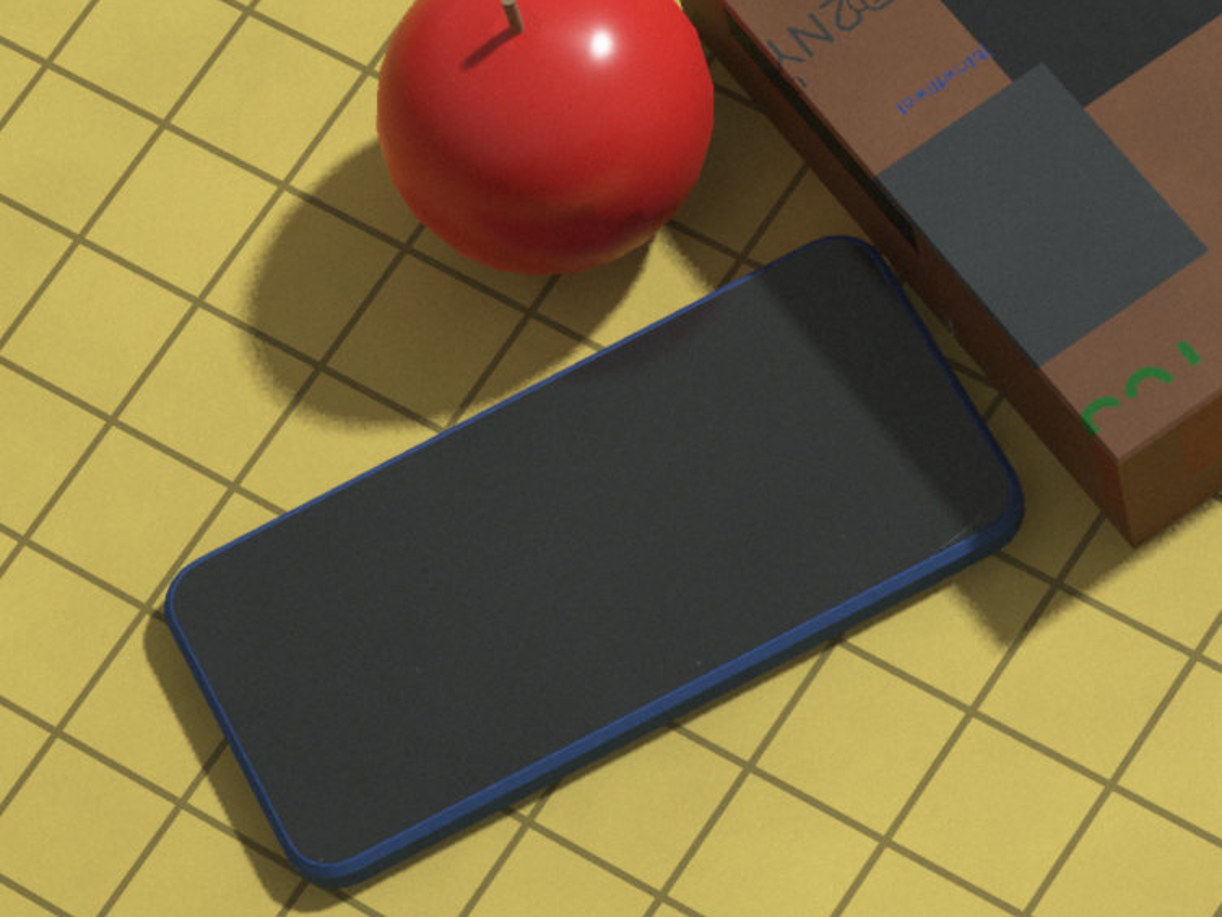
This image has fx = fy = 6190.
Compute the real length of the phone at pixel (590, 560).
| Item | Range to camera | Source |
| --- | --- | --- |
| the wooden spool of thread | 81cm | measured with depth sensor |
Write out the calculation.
Depth ≈ 111.4 cm
Endpoints: (229, 746), (952, 372)
Apparent span = sqrt((952 - 229)^2 + (746 - 372)^2) = 814 px
Actual span = depth * apparent span / focal length = 111.4 * 814 / 6190 = 14.6 cm
